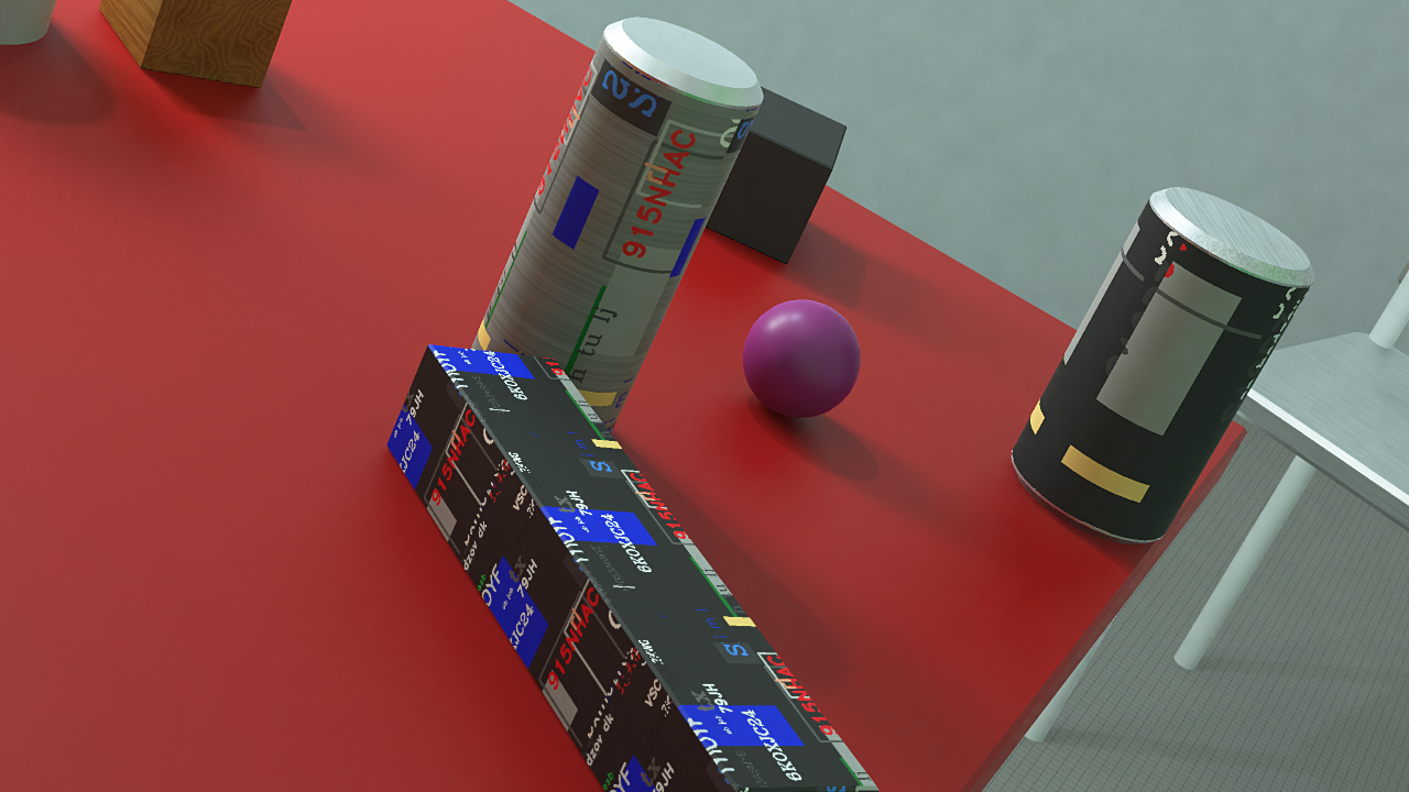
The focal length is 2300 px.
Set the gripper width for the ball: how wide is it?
around 4.2 cm
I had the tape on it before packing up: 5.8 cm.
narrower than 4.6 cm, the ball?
no
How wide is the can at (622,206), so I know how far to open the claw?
around 7.2 cm
